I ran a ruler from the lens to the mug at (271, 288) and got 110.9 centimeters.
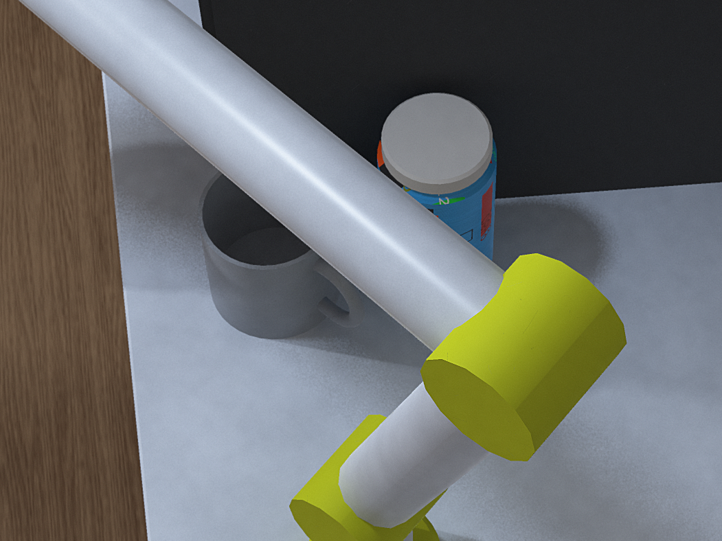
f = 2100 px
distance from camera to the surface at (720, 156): 117.7 centimeters
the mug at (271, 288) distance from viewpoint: 110.9 centimeters
